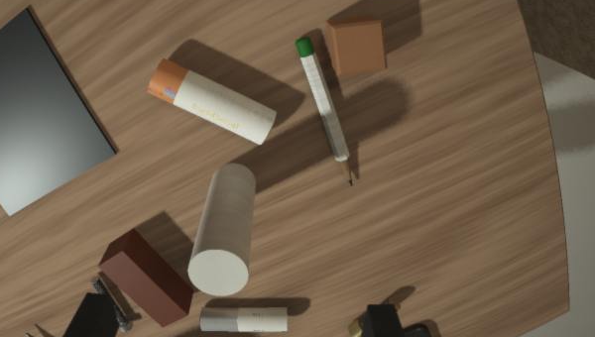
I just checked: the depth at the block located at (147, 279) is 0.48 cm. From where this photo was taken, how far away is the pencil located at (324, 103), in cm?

24.2 cm

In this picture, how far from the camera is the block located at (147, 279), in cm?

0.48 cm can't be right. It looks like about 26.9 cm.

